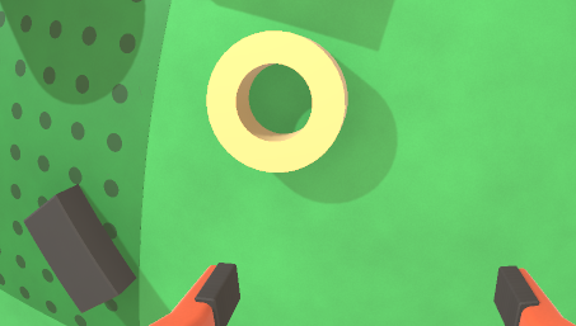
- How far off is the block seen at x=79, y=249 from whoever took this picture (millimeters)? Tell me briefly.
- Estimated at 207 mm.
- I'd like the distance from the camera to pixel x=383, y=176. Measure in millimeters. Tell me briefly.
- 190 mm from the camera.
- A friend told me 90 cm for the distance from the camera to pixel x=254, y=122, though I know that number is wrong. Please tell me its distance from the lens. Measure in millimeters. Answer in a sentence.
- It's about 191 mm away.
